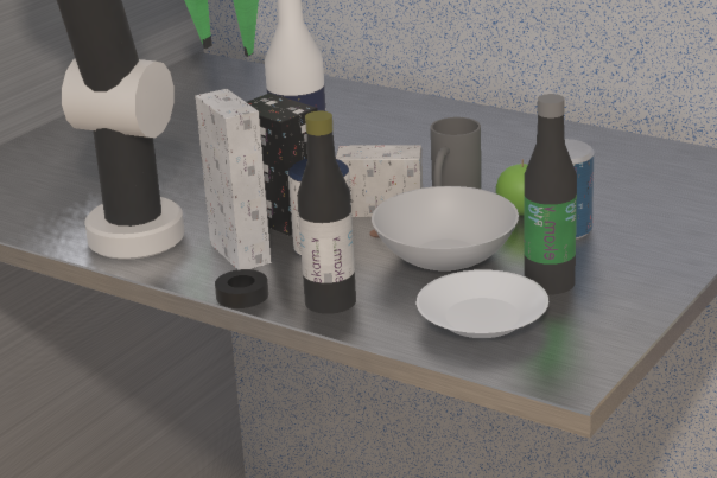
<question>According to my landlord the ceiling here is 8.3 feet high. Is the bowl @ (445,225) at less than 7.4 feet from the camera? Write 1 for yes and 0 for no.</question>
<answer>1</answer>
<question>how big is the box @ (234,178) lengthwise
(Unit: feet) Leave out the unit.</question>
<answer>0.7</answer>
